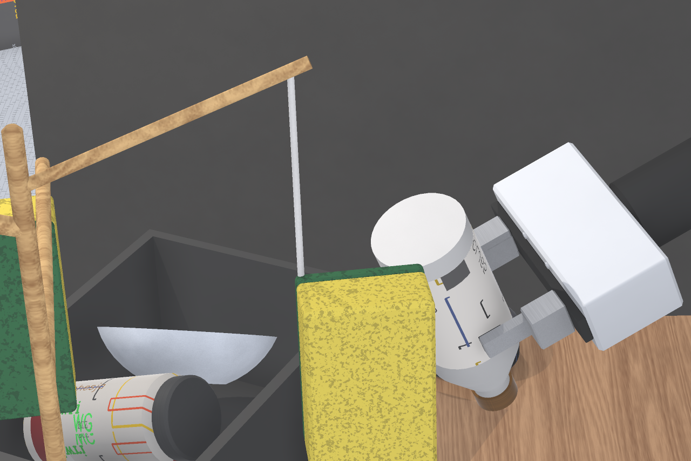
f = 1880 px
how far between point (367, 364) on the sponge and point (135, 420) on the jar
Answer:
50.9 centimetres
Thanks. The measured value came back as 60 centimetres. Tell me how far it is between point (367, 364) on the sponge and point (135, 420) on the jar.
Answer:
60 centimetres
